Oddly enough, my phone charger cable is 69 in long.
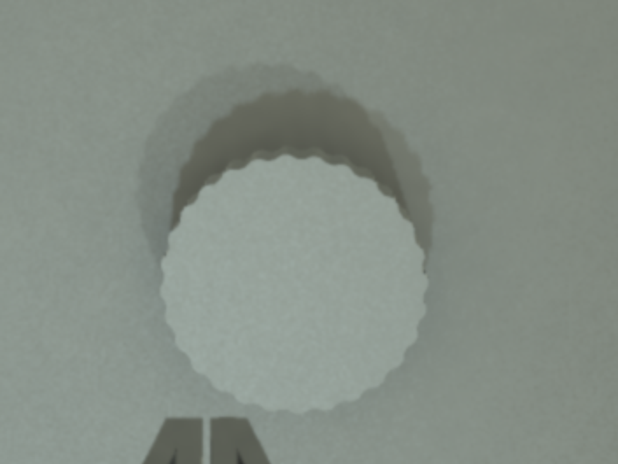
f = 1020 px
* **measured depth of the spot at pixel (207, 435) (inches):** 8.9
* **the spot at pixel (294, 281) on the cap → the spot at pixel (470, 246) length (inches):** 1.5
